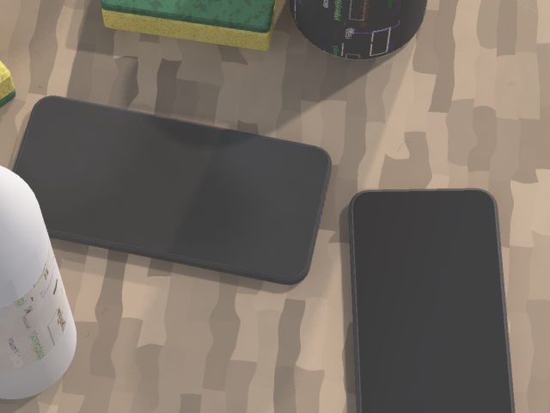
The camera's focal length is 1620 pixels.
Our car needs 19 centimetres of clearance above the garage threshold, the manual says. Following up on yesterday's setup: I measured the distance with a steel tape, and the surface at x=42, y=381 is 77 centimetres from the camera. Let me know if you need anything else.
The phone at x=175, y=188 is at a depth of 82 centimetres.
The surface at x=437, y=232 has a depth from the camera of 81 centimetres.
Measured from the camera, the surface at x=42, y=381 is 77 centimetres away.
